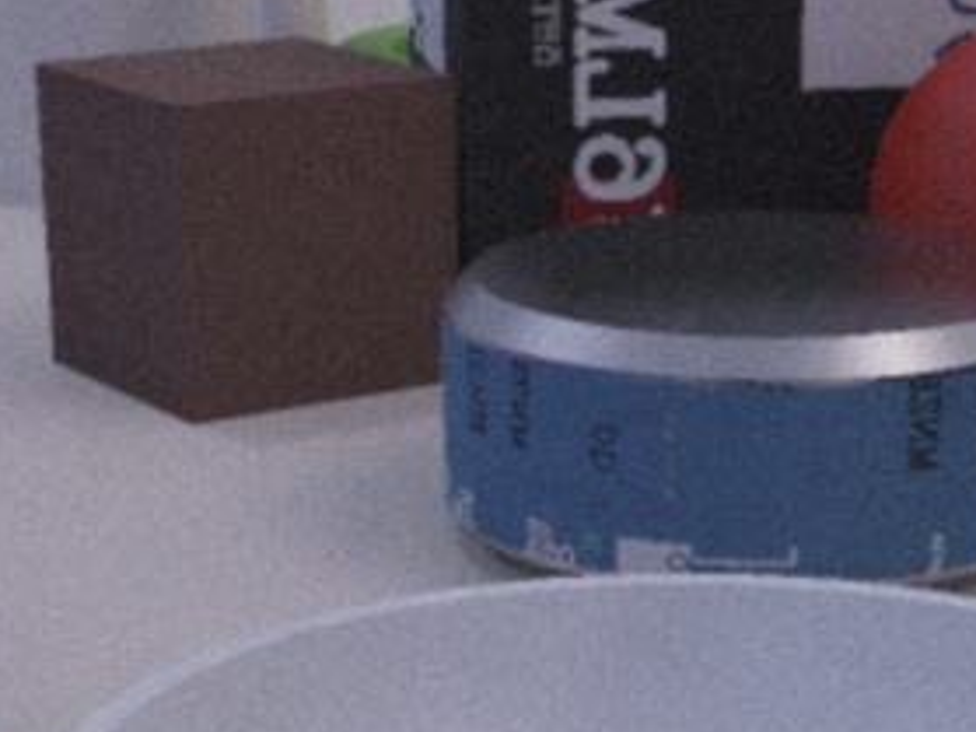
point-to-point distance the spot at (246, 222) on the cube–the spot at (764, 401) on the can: 12.3cm
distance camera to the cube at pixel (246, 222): 48.6cm
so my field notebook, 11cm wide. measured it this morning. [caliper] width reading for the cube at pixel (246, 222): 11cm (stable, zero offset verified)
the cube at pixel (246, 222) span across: 11cm
